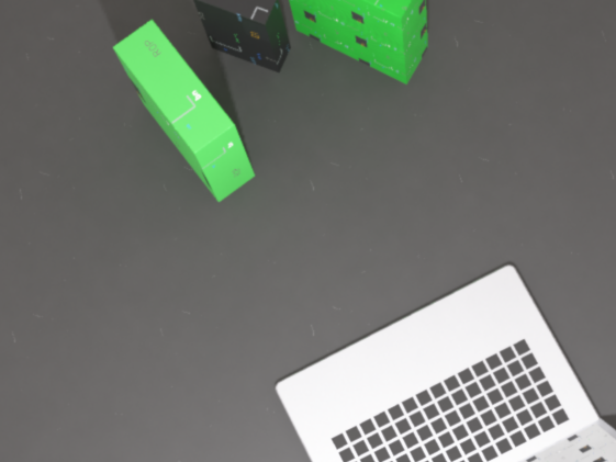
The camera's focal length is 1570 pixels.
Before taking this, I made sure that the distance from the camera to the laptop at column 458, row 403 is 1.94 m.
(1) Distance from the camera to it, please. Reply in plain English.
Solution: Seen from the camera, the laptop at column 458, row 403 lies at a depth of 1.94 m.
